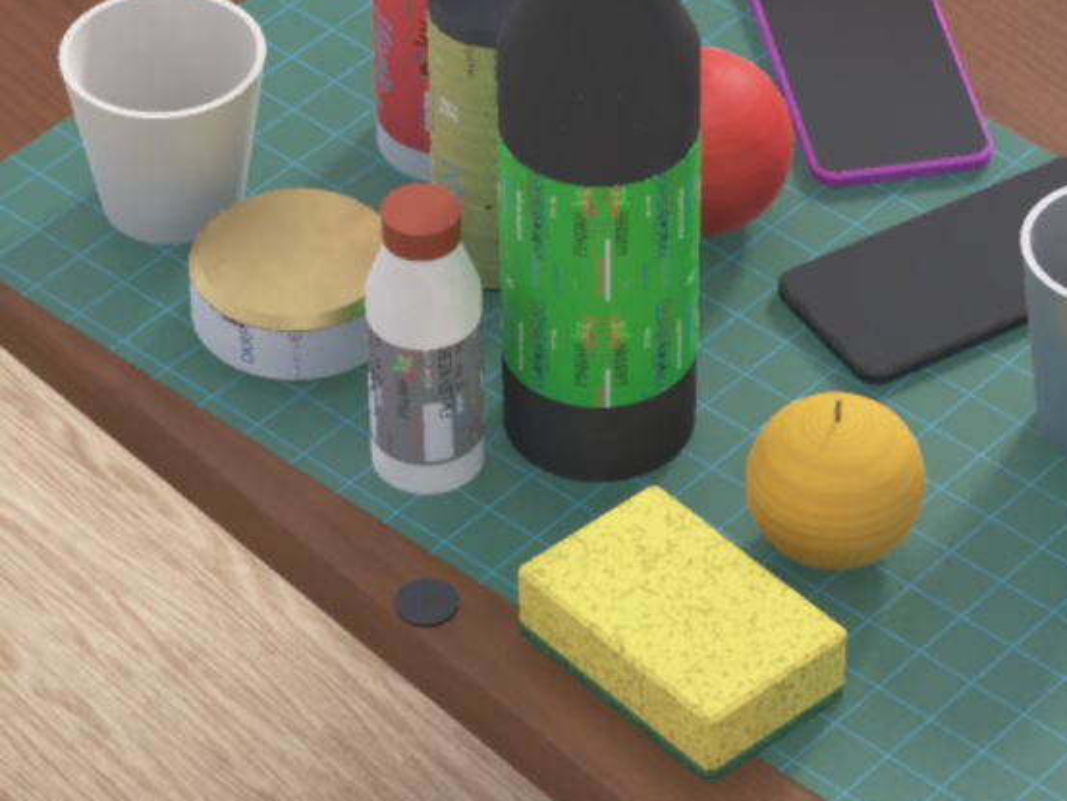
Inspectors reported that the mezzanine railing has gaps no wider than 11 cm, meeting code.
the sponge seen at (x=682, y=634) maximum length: 11 cm
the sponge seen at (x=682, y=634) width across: 8 cm
